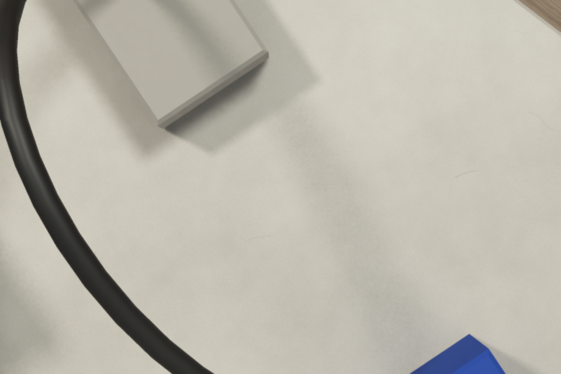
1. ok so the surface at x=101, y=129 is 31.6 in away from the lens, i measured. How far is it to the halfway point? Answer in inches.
That comes to 15.8 in.
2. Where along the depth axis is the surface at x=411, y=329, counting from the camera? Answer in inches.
31.6 in from the camera.
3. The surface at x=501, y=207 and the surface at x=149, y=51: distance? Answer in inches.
7.4 in
